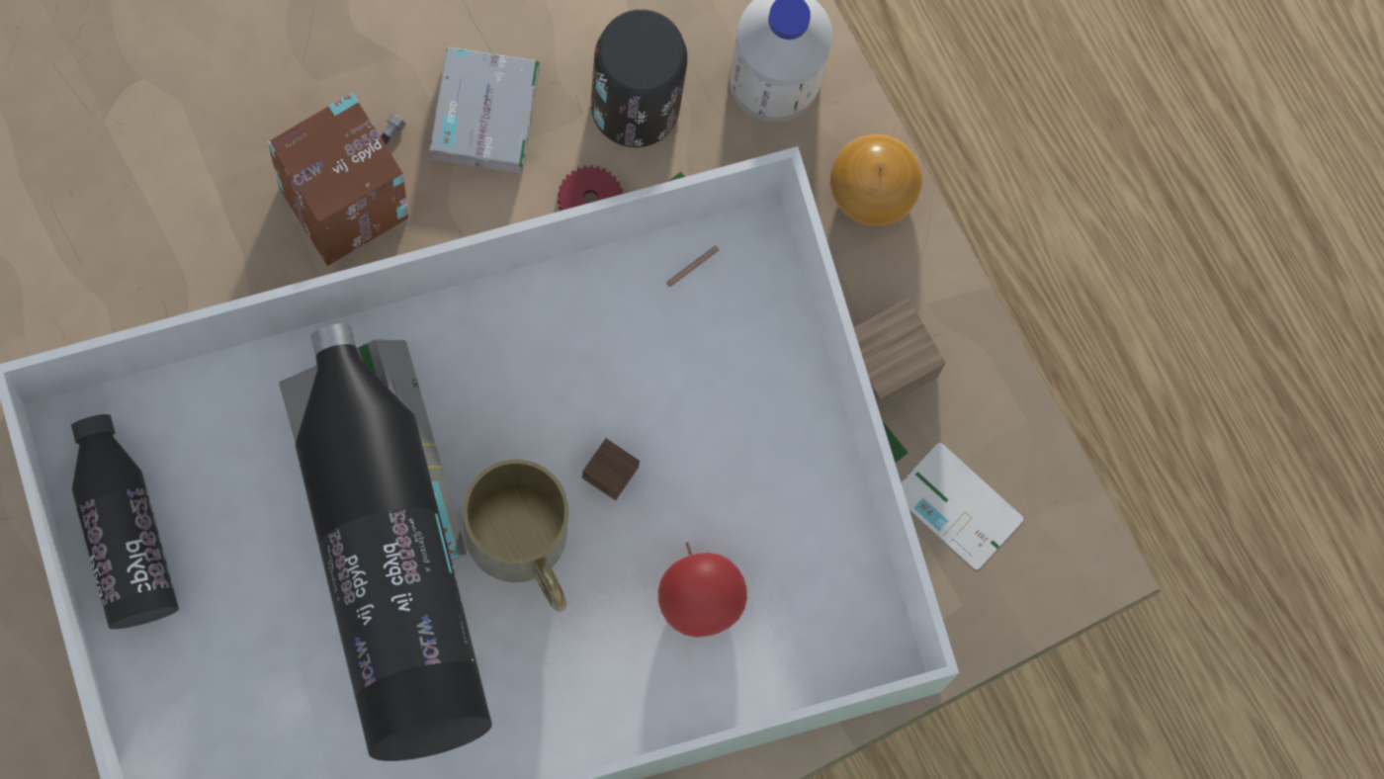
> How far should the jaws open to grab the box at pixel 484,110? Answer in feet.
0.2 feet
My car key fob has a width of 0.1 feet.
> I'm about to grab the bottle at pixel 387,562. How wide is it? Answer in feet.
0.3 feet
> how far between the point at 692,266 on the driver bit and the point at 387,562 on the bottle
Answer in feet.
1.2 feet
